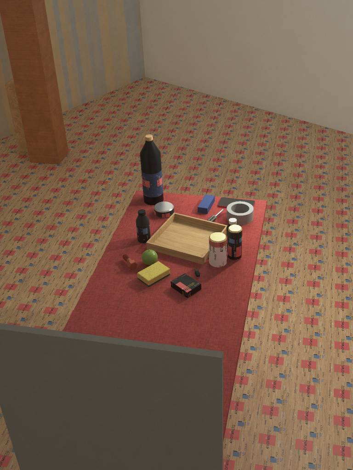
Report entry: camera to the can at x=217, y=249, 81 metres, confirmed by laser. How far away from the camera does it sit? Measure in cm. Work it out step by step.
81 metres can't be right, so I'll go by the picture.
True size ≈ 6.2 cm
Edge pixels: (209, 249), (226, 249)
Size in pixels = 226 − 209 = 17 px
Focal length ≈ 610 px
Distance from the camera = focal length × true size ÷ size in pixels = 610 × 6.2 ÷ 17 = 222.5 cm
